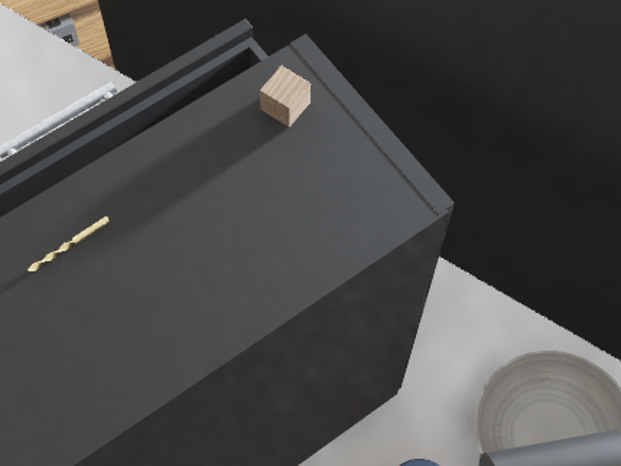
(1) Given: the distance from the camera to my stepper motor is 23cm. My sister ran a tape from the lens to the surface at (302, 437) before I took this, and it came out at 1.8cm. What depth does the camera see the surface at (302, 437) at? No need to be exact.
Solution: Roughly 124cm. The 1.8cm figure must have the wrong number or unit.
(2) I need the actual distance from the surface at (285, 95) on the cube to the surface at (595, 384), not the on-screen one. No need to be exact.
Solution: 63cm
